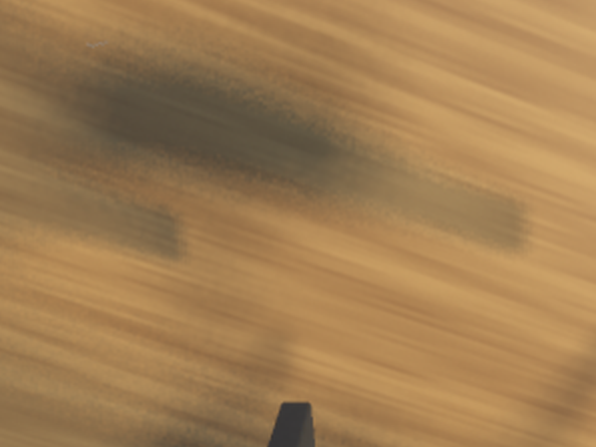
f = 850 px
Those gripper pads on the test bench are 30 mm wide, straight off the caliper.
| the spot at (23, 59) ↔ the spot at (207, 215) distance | 51 mm |
